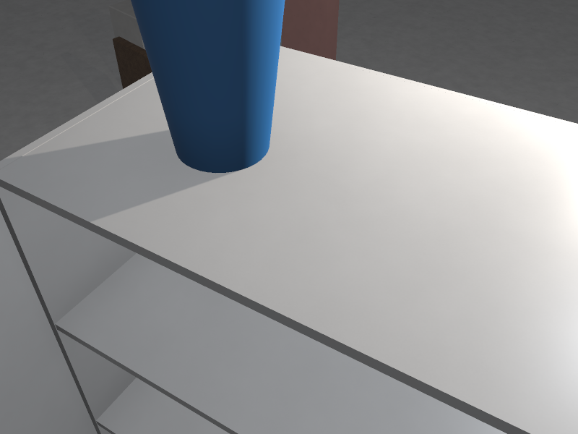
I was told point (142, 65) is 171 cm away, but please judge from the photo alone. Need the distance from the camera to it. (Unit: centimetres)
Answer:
Around 201 cm.
